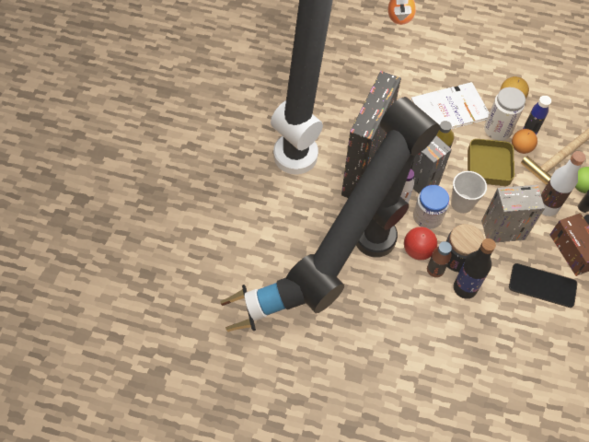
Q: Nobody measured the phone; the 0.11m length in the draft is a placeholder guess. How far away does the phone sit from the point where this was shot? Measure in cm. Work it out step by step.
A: Actual size ≈ 15.9 cm
Edge pixels: (510, 276), (575, 294)
Size in pixels = √((575 − 510)² + (294 − 276)²) = 67 px
Focal length ≈ 720 px
Distance = focal length × actual size / size in pixels = 720 × 15.9 / 67 = 170.9 cm
